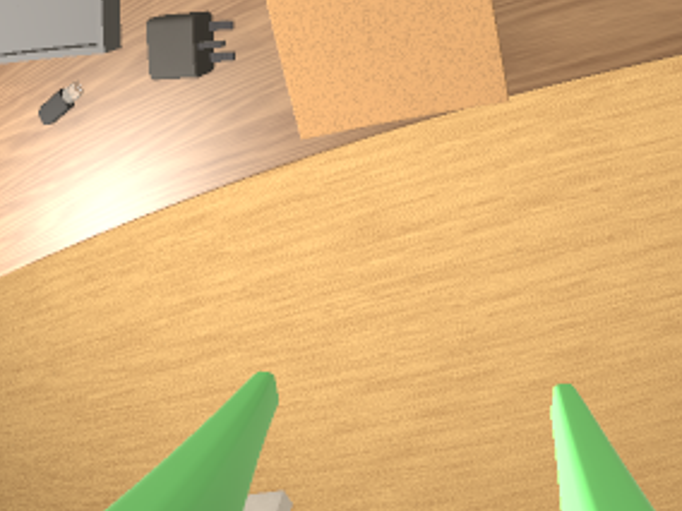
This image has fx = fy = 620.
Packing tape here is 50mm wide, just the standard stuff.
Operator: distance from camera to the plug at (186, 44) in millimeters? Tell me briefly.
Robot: That's 385mm.
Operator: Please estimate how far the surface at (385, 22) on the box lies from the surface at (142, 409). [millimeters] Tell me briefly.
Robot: My estimate is 1846mm.
